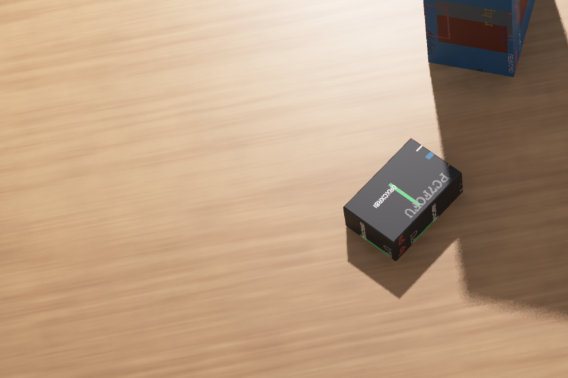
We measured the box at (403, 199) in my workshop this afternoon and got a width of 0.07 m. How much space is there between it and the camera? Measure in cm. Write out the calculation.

True span = 7.0 cm, as given
Edge pixels: (376, 173), (430, 224)
Span in pixels = sqrt((430 - 376)^2 + (224 - 173)^2) = 74 px
Focal length ≈ 2250 px
Distance from the camera = focal length * true span / span in pixels = 2250 * 7.0 / 74 = 212.8 cm
